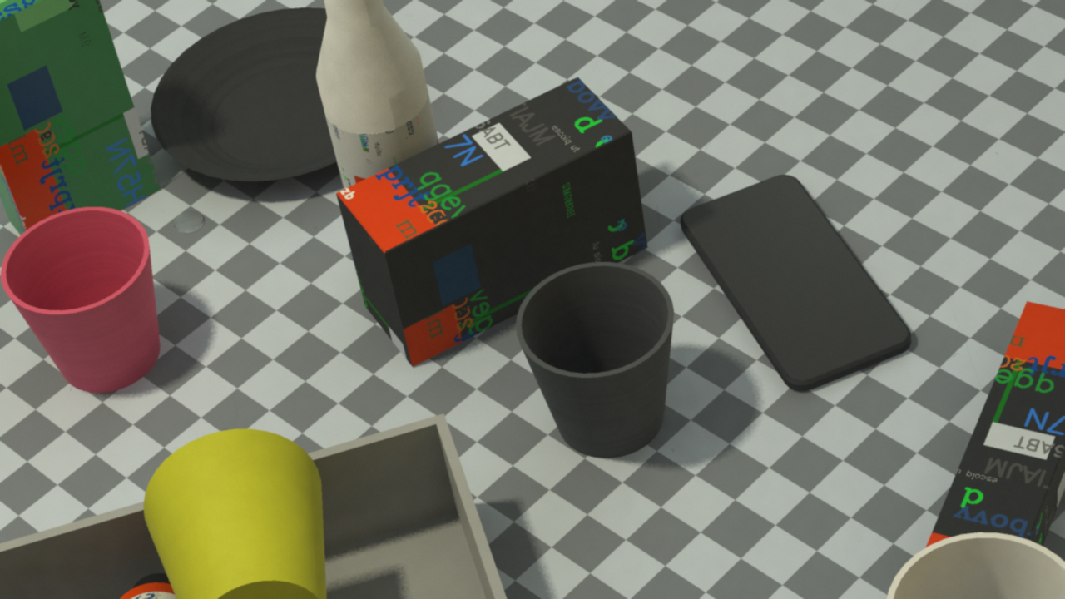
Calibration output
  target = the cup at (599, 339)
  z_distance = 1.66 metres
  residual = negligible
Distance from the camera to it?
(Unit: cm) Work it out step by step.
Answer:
Depth: about 166.0 cm, as given
There's nothing to calculate: the depth is 166.0 cm.
